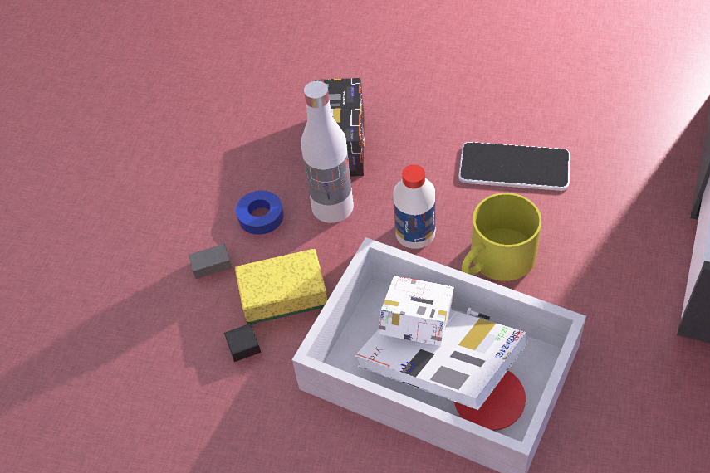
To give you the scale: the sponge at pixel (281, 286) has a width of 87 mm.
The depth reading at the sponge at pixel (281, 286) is 990 mm.
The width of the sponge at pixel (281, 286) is 87 mm.
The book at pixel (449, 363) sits 905 mm from the camera.
